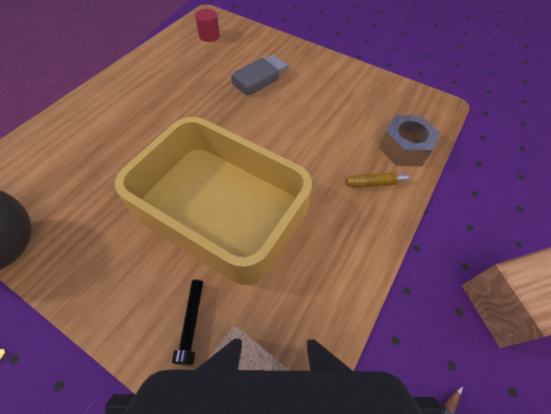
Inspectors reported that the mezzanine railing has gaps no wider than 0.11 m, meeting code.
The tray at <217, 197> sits 0.24 m from the camera.
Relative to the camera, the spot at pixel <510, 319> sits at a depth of 0.18 m.
